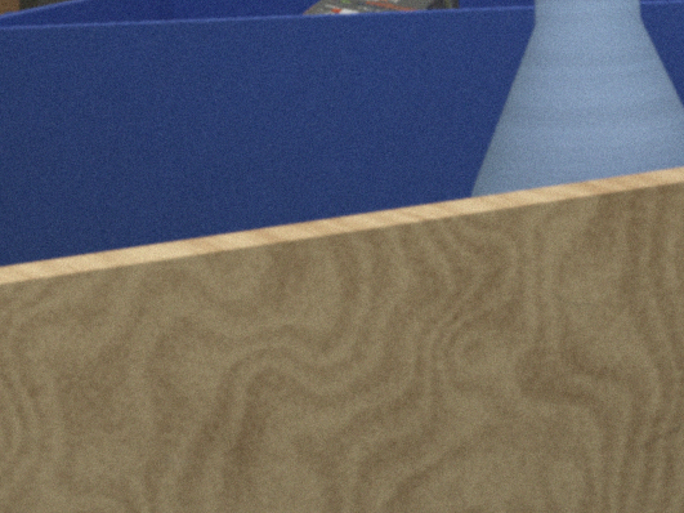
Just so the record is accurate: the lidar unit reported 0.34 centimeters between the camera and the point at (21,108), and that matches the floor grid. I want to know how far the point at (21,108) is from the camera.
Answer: 0.34 centimeters can't be right. It looks like about 96.5 centimeters.
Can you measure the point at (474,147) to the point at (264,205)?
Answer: ~10.7 centimeters.
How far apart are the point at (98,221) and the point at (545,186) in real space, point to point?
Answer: ~41.7 centimeters.
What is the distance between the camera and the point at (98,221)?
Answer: ~96.4 centimeters.
